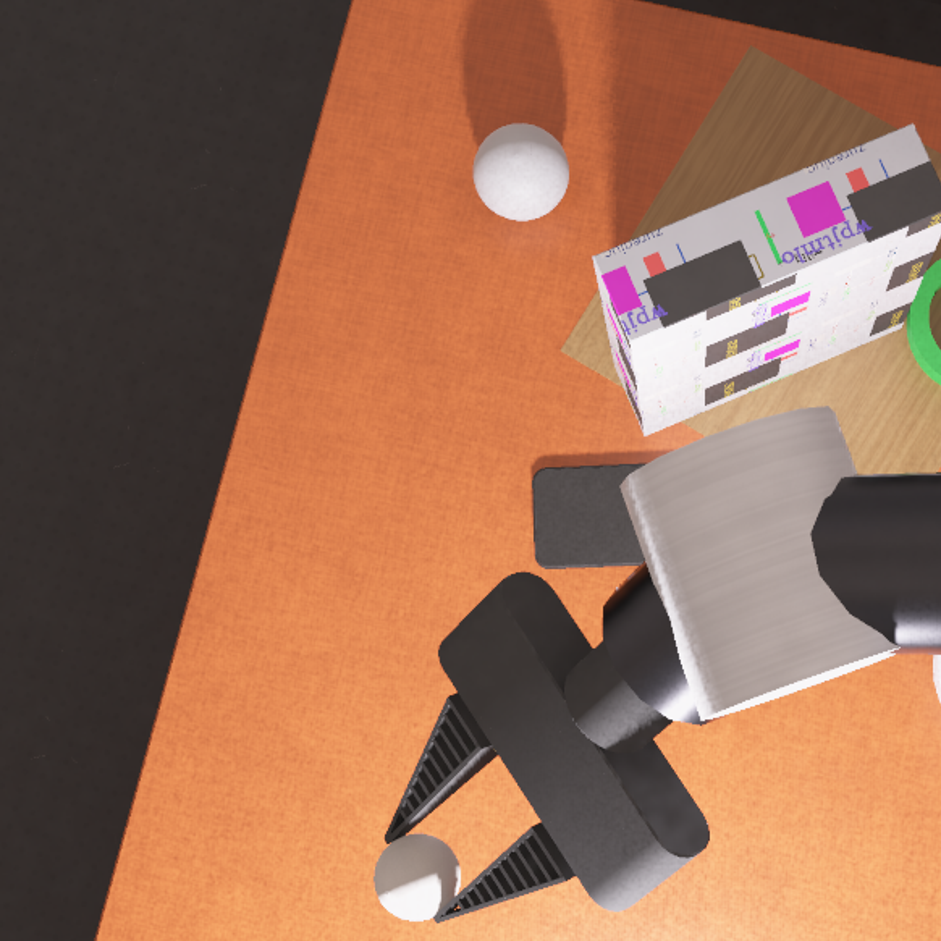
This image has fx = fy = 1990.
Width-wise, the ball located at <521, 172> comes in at 2.5 in.
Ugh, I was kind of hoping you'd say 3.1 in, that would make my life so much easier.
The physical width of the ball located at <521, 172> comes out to 2.5 in.
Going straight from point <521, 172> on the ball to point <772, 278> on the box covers 12.1 in.
